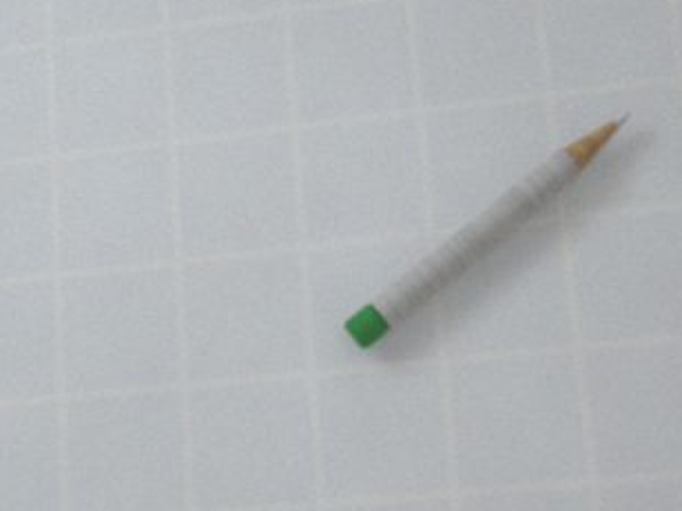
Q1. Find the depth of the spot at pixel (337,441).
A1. That's 282 mm.

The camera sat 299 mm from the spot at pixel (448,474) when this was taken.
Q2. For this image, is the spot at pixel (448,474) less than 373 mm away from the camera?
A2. Yes

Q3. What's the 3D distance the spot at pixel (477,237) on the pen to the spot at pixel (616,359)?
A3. It comes to 48 mm.

